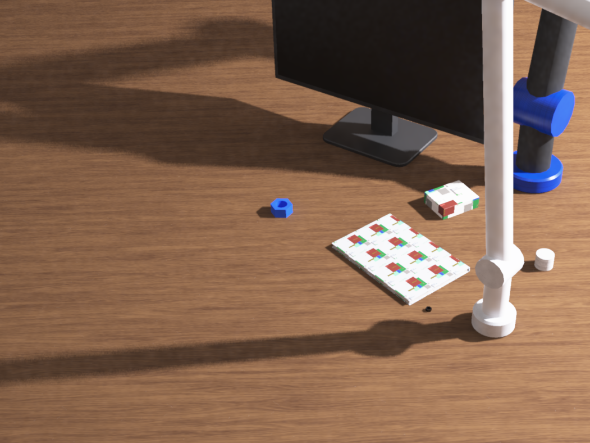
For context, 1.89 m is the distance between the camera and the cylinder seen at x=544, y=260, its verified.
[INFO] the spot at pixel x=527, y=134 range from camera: 2.06 m
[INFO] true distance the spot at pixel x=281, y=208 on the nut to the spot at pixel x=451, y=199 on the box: 0.34 m
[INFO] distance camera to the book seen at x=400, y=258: 1.93 m
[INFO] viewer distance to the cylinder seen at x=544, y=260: 1.89 m
